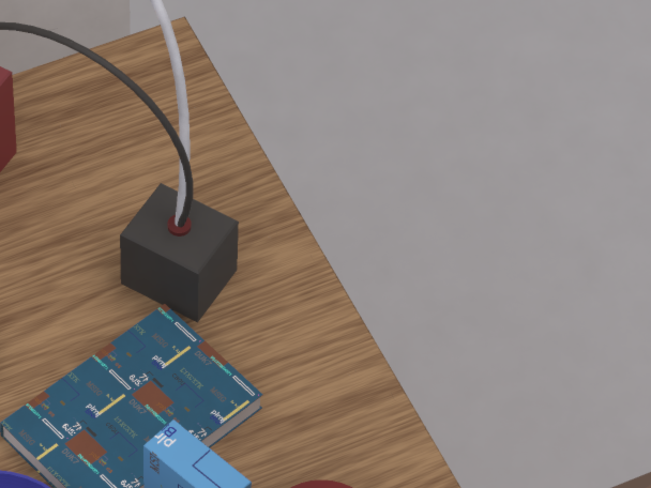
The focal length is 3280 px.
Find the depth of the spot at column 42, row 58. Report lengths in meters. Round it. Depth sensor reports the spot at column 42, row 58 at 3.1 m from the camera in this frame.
3.1 m
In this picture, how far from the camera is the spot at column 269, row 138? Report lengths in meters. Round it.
3.5 m
